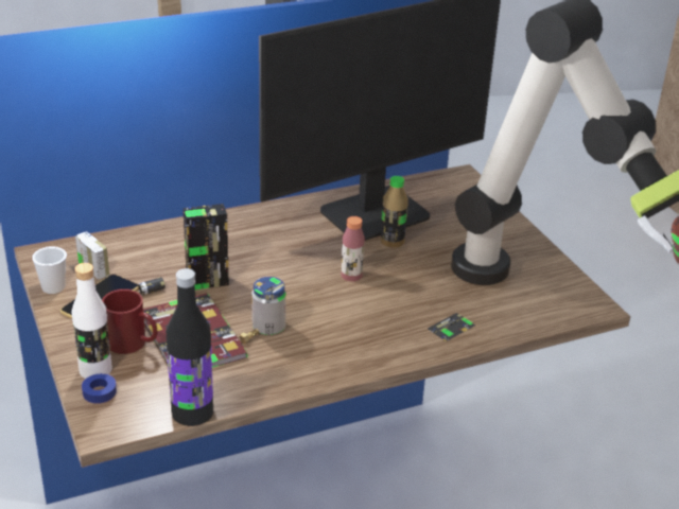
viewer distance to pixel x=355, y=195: 2.57 m
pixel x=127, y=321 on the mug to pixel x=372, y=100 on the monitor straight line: 0.73 m
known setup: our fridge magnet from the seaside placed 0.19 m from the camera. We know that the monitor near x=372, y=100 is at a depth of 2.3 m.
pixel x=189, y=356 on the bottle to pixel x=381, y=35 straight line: 0.83 m
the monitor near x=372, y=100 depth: 2.3 m
